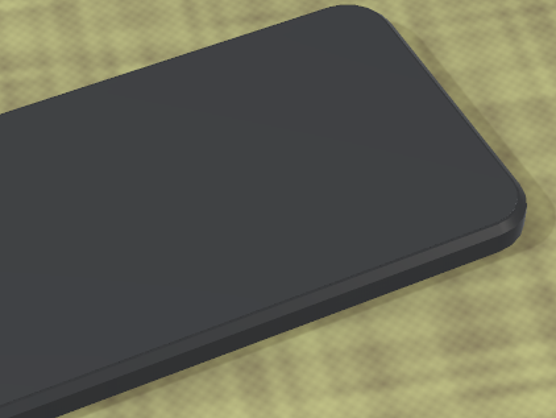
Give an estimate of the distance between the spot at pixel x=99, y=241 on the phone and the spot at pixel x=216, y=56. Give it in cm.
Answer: Roughly 5.7 cm in a straight line.
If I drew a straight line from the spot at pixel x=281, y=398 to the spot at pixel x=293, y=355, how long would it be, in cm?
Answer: approx 1.1 cm
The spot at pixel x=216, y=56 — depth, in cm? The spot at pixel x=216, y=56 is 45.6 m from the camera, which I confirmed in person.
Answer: 45.6 m can't be right. It looks like about 45.6 cm.
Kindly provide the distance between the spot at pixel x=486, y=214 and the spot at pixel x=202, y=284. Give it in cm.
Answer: roughly 5.8 cm
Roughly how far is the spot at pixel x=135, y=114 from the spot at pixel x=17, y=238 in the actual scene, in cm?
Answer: It's about 4 cm.
